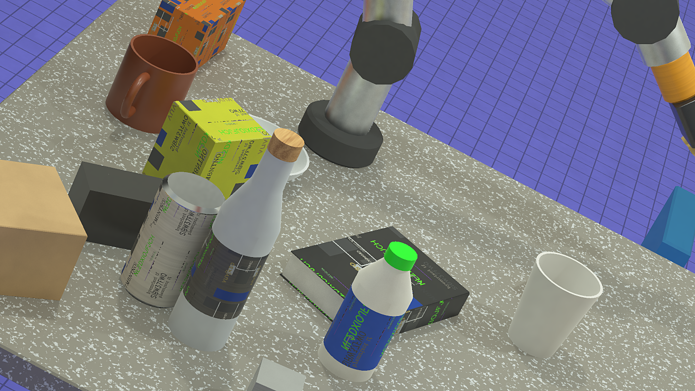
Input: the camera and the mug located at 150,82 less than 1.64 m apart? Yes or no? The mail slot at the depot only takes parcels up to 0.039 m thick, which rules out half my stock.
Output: No.
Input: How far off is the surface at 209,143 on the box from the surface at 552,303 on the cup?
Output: 0.4 m.
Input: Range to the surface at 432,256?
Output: 2.27 m.
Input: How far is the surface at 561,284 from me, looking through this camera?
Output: 2.21 m.
